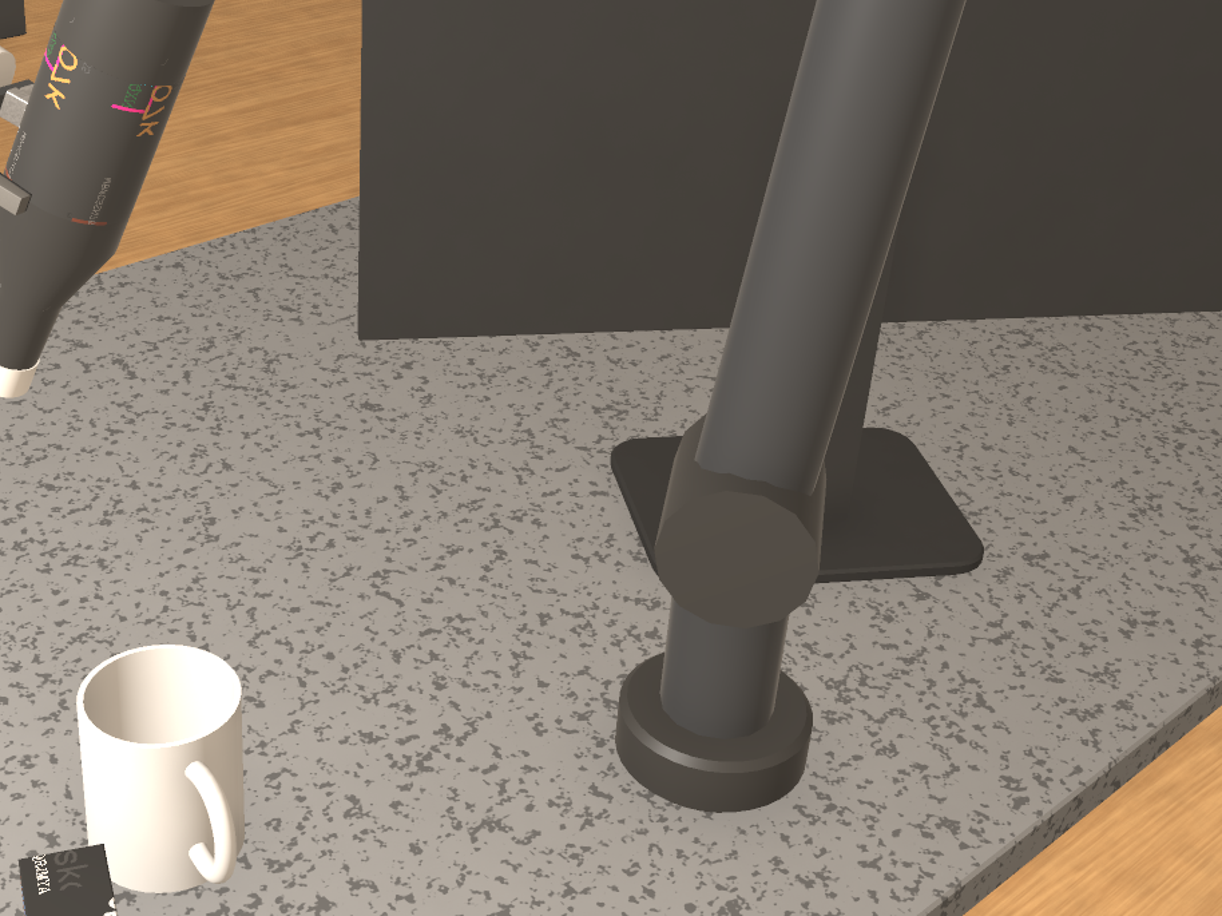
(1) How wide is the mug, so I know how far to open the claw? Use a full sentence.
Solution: The width across the mug works out to 7.4 centimetres.
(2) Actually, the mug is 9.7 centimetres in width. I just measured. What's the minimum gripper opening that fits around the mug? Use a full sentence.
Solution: The width of the mug is 9.7 centimetres.
